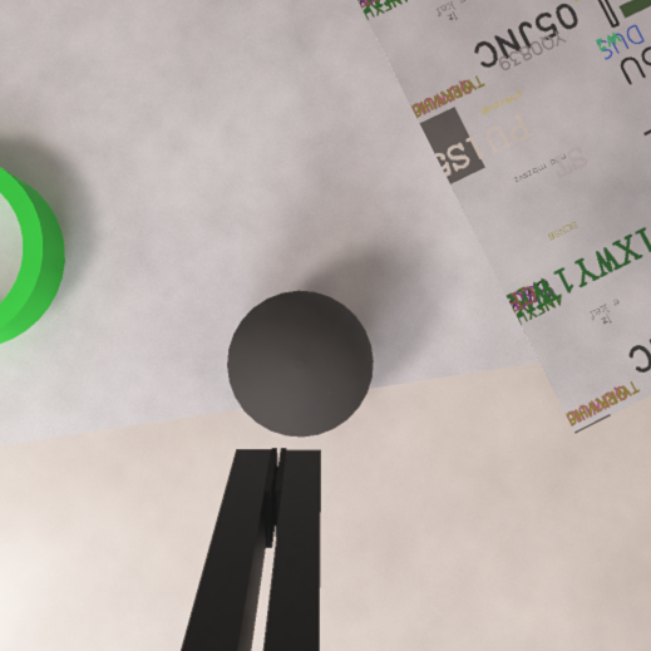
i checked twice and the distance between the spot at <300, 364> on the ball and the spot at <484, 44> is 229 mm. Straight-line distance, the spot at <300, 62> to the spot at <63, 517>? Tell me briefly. It comes to 295 mm.
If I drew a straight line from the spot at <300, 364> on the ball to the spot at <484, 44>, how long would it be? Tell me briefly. 229 mm
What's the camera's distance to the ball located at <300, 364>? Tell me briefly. That's 249 mm.
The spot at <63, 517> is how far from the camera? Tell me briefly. That's 317 mm.
